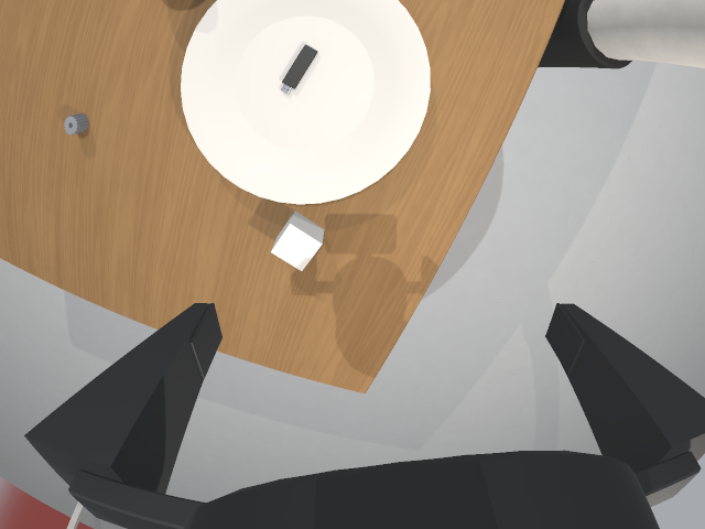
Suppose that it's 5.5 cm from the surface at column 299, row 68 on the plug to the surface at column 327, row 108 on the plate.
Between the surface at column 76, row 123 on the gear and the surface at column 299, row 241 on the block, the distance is 33 cm.
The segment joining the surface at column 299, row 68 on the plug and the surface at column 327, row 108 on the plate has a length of 5.5 cm.
